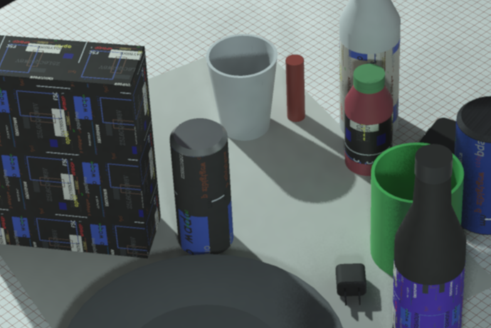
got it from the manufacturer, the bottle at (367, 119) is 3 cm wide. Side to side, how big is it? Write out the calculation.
True span = 3.0 cm, as given
So the width is 3.0 cm.
